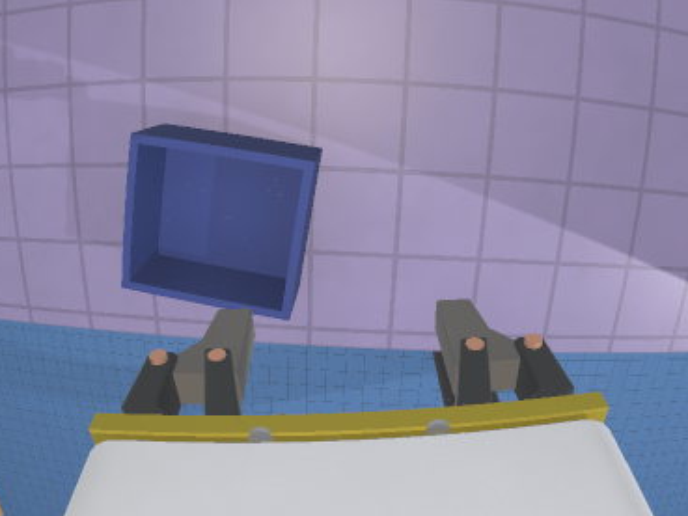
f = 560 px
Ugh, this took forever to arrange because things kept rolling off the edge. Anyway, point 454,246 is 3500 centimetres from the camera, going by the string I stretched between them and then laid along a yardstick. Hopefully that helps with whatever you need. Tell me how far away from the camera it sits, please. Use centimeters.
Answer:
About 31.3 centimetres, going by the photo. Is 3500 centimetres a typo?
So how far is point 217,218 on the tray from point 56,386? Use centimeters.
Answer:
106.1 centimetres
